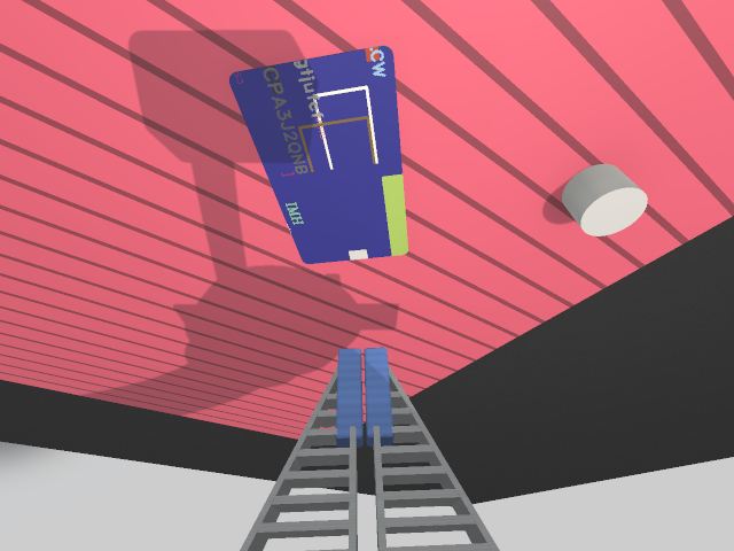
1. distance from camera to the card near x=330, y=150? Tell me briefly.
Looks like 11.9 cm.
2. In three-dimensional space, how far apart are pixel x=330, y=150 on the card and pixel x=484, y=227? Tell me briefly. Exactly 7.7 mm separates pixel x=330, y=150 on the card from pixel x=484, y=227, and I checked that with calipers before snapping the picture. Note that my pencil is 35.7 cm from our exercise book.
I think there's been a mix-up: it looks like 7.7 cm, not 7.7 mm.
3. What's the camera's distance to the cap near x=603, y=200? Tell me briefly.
Close to 11.2 cm.
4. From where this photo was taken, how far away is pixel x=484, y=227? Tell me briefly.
The depth is 14.4 cm.
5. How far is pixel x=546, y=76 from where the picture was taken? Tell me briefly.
It's 10.1 cm away.
